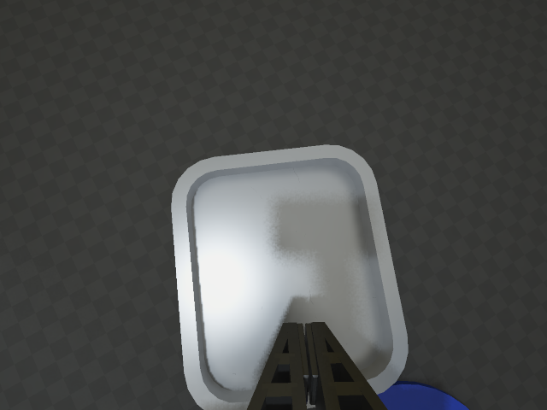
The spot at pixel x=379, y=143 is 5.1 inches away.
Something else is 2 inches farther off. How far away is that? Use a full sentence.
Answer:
That comes to 7.1 inches.
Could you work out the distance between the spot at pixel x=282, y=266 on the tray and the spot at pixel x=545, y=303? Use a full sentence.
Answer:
The segment joining the spot at pixel x=282, y=266 on the tray and the spot at pixel x=545, y=303 has a length of 4.3 inches.
